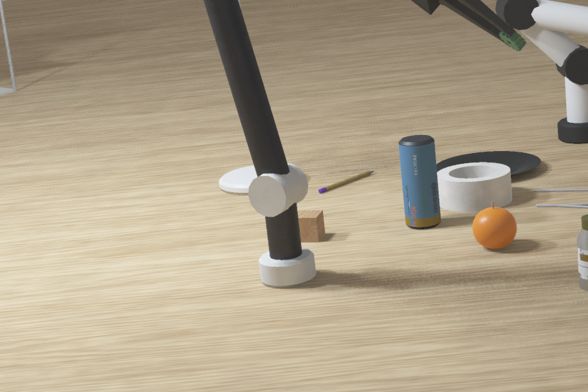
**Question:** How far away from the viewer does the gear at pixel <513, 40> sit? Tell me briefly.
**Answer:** Around 1.48 metres.

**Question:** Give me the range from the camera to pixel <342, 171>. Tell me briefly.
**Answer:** Roughly 2.28 metres.

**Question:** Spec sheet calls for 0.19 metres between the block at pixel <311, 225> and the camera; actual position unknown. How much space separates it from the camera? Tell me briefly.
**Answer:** 1.89 metres or so.

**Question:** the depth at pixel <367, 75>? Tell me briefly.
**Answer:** About 3.19 metres.

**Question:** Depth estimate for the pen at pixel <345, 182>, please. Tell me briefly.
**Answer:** Roughly 2.19 metres.

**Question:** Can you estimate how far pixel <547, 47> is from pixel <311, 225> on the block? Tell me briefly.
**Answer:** 0.64 metres or so.

